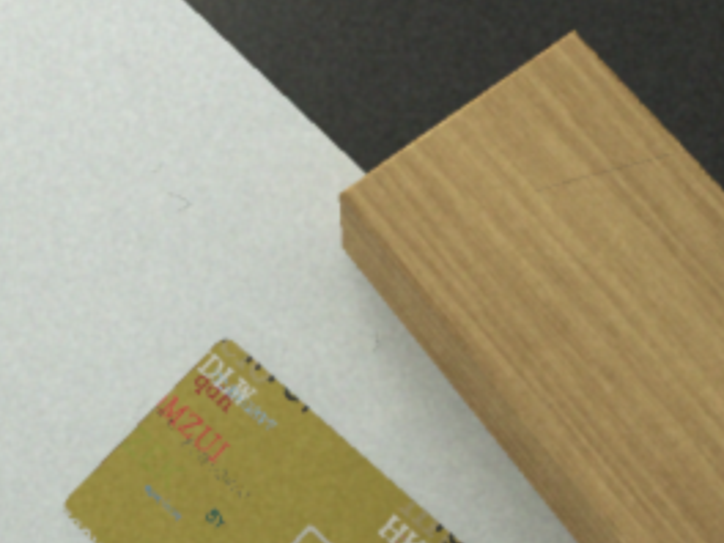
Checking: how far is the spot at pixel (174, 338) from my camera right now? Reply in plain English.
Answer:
Maybe 26.3 centimeters.
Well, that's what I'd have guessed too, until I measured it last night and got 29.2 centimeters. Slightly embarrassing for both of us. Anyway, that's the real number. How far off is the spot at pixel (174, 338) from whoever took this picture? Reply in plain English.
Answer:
No need to estimate: it's 29.2 centimeters.
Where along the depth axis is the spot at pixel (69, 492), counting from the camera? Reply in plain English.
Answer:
27.8 centimeters from the camera.
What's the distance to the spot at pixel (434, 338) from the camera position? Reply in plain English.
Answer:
Depth: 27.2 centimeters.
